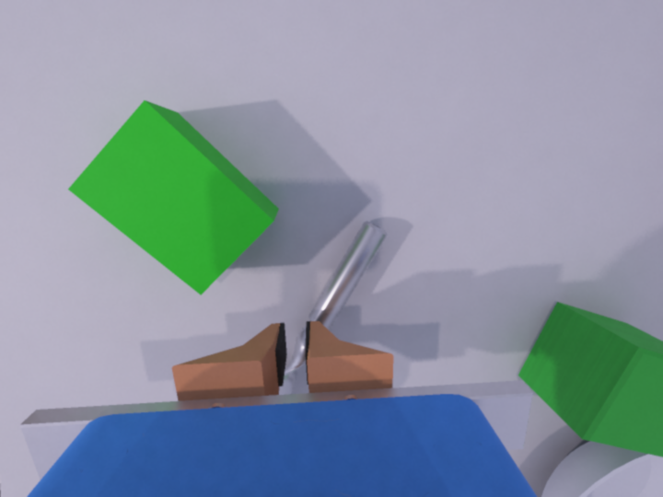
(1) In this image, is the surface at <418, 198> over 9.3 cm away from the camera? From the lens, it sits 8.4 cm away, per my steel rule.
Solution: Nope
